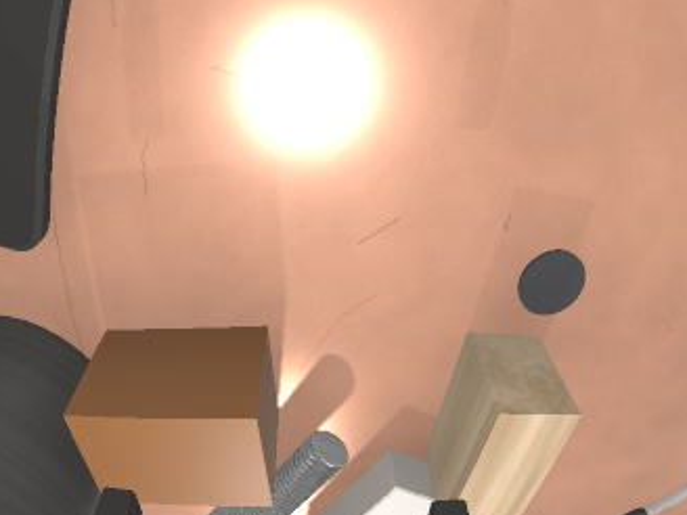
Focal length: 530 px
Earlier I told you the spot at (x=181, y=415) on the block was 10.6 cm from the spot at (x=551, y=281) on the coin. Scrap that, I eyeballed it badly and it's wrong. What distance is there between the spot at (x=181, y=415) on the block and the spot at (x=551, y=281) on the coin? ~11.7 cm.
